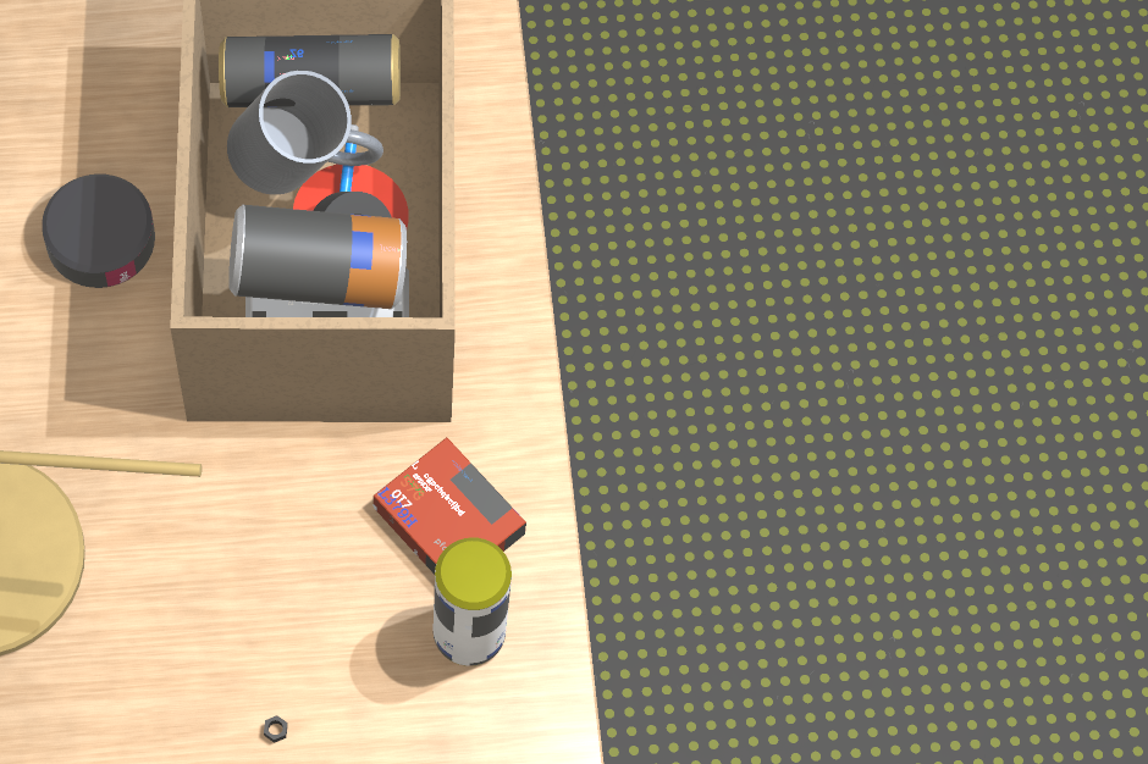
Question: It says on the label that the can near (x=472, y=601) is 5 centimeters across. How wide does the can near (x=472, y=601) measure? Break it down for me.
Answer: Physical size ≈ 5.0 cm (from the question)
No estimate is needed, so the answer is 5.0 cm.
